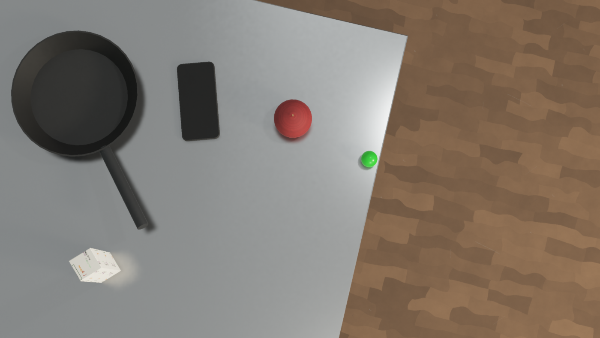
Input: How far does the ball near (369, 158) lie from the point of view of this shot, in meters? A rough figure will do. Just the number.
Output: 2.1
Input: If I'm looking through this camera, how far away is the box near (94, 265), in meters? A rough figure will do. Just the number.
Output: 1.9
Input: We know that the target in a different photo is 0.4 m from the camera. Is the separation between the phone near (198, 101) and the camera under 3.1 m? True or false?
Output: true
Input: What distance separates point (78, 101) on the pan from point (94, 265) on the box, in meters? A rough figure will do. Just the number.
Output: 0.4
